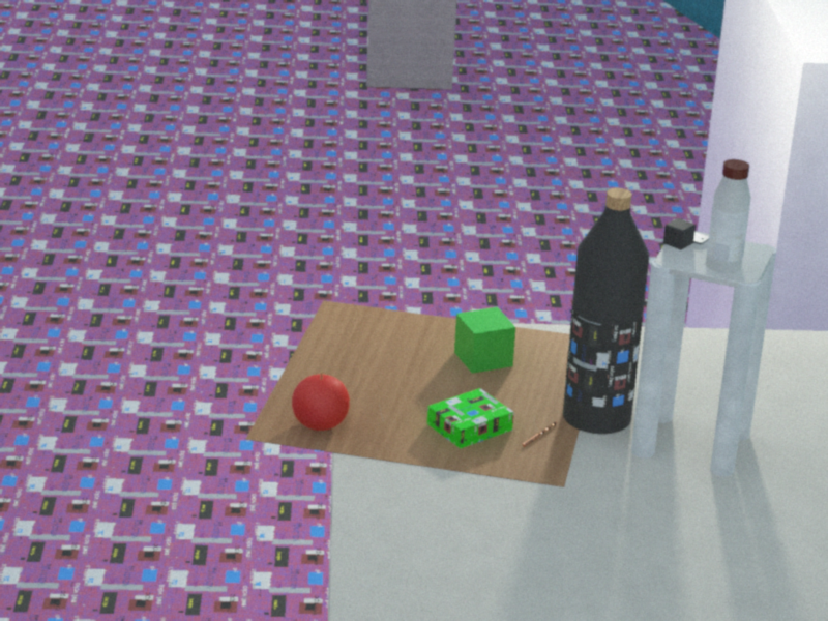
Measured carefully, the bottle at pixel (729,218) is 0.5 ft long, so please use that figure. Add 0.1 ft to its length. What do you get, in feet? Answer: 0.6 ft
